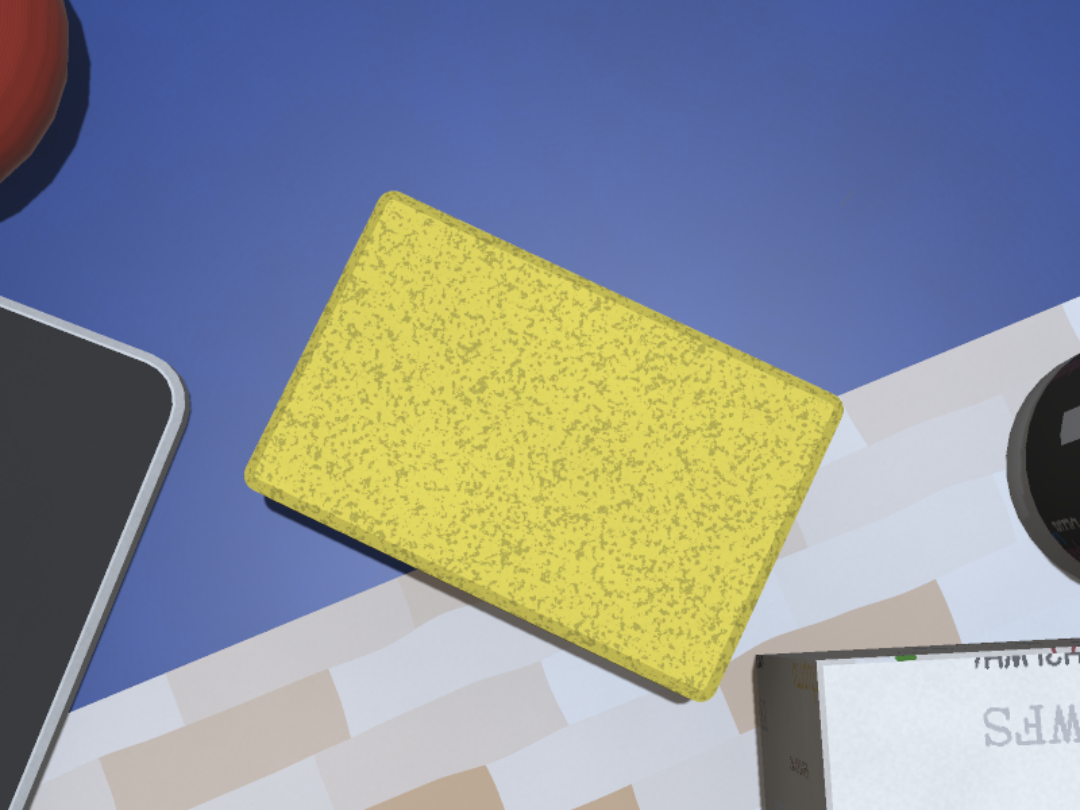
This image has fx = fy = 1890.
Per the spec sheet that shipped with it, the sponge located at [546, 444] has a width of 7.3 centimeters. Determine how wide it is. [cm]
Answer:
7.3
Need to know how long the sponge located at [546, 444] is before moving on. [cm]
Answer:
11.3
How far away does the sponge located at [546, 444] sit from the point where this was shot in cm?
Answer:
41.1
